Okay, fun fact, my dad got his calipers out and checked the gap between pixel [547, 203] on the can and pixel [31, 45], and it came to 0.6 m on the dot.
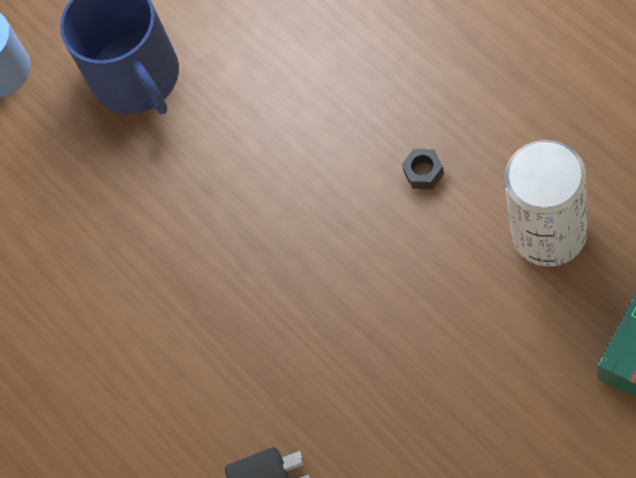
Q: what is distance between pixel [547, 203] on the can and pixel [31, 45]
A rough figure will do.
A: 0.6 m
